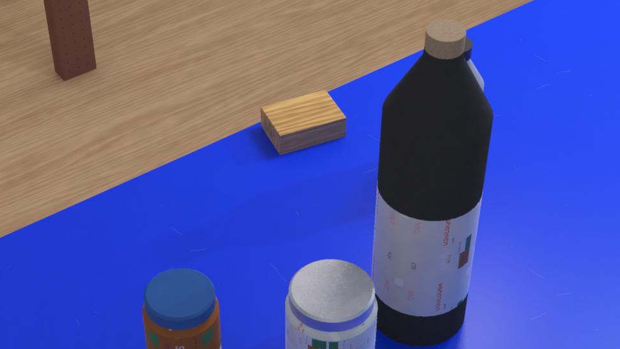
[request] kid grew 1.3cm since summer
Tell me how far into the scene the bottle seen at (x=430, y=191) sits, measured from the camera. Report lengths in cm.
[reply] 95.8
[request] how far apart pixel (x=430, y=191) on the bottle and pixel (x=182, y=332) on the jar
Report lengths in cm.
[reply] 23
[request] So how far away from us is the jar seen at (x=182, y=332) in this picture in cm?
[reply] 97.8
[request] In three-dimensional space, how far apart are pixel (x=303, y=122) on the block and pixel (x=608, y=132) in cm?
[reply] 33.1
